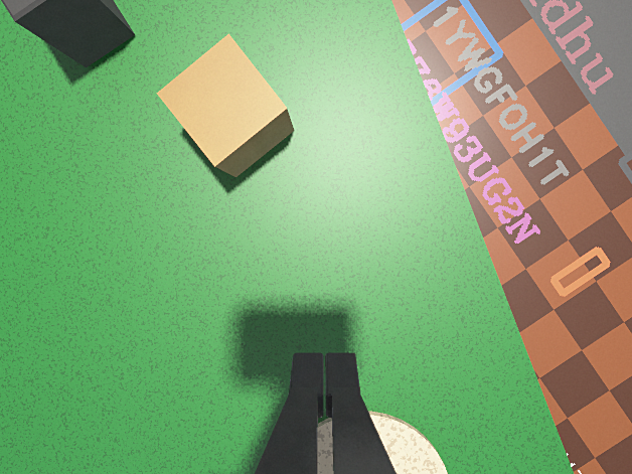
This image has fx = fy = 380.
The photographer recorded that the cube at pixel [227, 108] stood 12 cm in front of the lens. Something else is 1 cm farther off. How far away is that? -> Going by the figure you gave, it's 13 cm.
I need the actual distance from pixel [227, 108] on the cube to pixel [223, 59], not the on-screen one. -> I get 1.5 cm.
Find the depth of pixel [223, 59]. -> It's 11.9 cm away.
